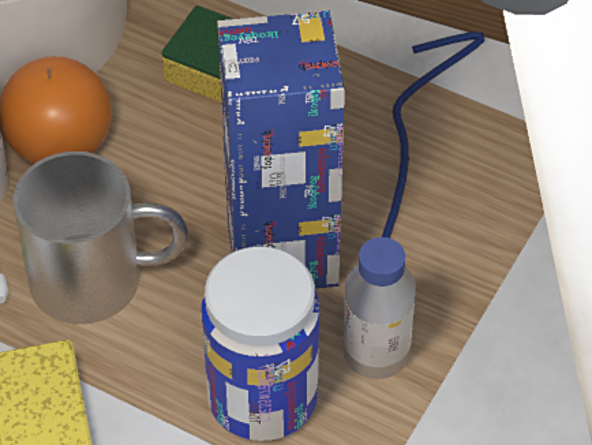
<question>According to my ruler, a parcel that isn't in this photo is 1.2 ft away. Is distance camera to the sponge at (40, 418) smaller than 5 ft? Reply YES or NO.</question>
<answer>YES</answer>
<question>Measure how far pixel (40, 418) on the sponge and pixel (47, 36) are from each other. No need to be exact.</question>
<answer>1 ft</answer>
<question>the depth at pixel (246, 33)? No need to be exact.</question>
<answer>4 ft</answer>
